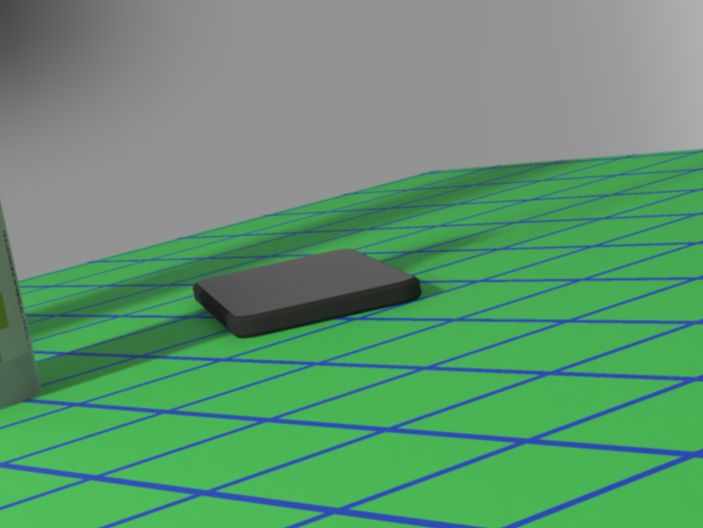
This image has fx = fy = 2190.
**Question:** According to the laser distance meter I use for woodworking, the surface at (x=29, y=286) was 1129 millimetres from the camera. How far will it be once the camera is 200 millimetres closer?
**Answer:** That comes to 929 millimetres.

